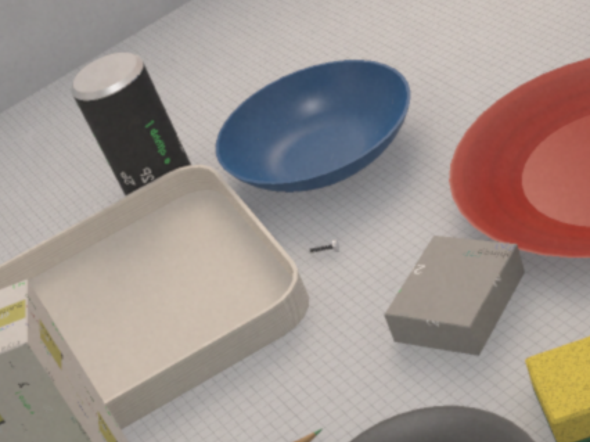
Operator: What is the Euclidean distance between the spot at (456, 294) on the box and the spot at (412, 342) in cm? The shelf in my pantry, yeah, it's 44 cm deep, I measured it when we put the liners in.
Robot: 4.7 cm.
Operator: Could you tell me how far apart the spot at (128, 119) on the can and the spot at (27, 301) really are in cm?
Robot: 31.8 cm.
